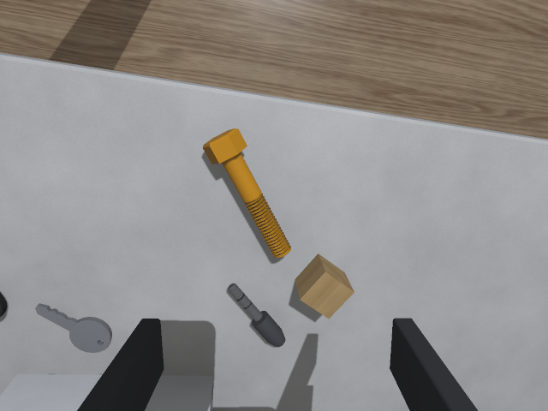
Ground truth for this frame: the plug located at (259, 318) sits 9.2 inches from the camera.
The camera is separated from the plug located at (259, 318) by 9.2 inches.
